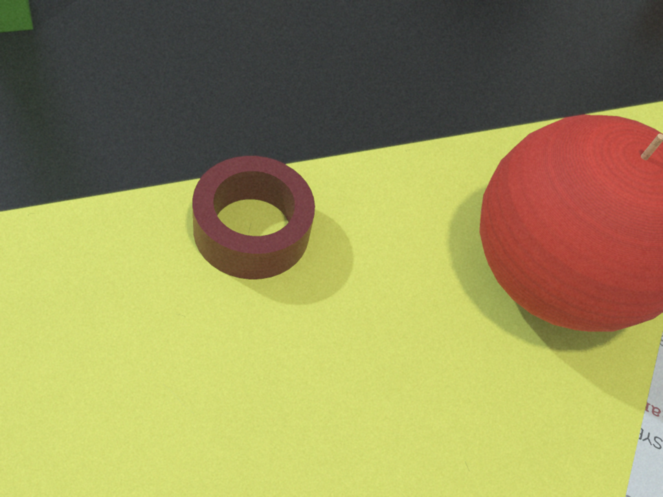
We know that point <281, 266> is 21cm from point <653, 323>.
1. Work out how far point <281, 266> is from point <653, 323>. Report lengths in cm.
21cm
